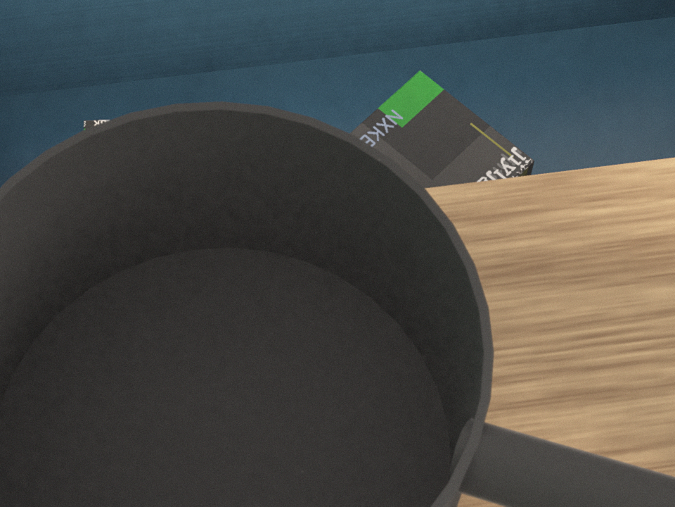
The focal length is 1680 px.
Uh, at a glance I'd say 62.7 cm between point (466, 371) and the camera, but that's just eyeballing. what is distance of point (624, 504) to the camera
47.1 cm
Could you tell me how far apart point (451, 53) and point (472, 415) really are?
36.5 cm
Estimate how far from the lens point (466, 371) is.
53.5 cm
